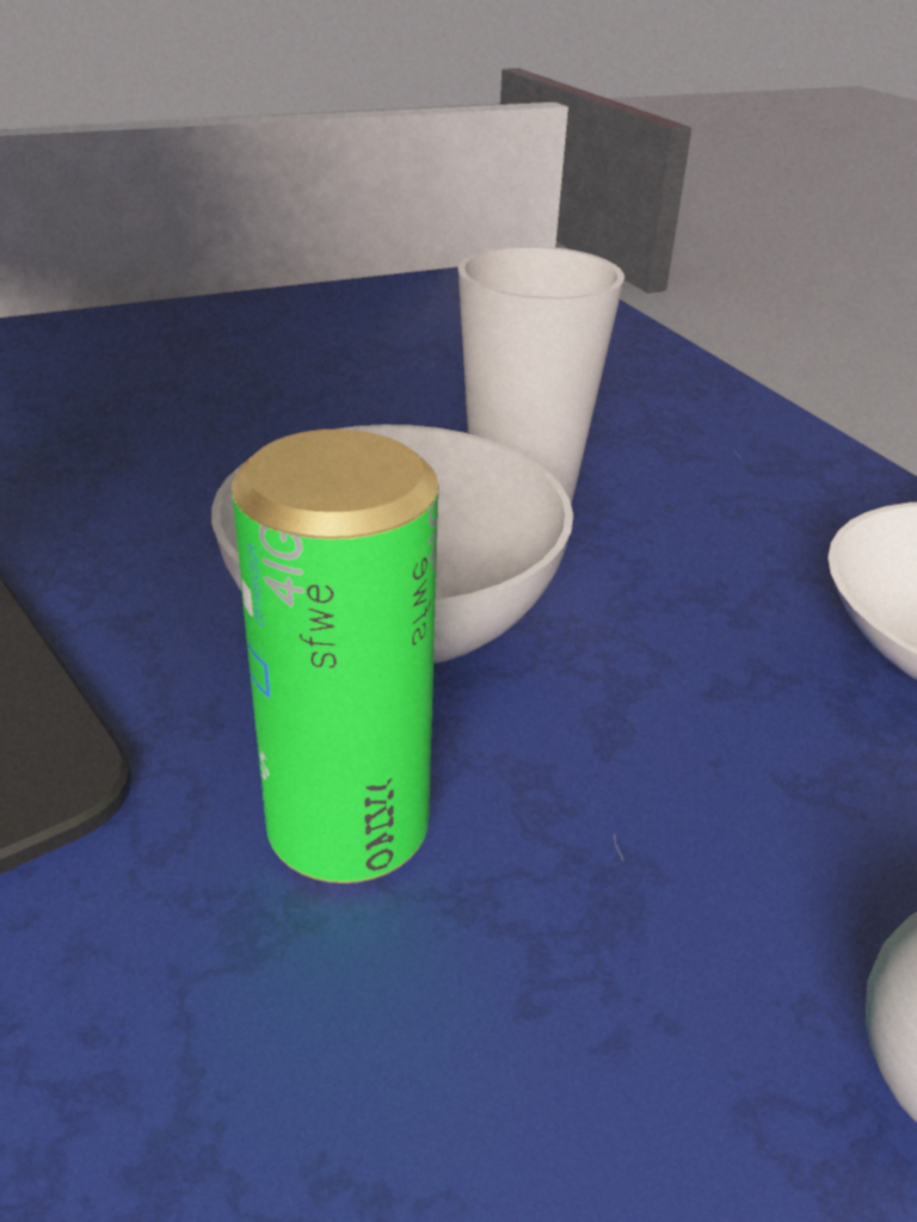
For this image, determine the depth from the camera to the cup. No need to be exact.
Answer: 45 cm.
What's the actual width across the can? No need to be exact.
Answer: 5 cm.
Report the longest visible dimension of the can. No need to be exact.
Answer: 14 cm.
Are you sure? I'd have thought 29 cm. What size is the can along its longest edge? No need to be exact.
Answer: 14 cm.
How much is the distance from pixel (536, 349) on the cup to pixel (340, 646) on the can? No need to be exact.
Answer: 23 cm.
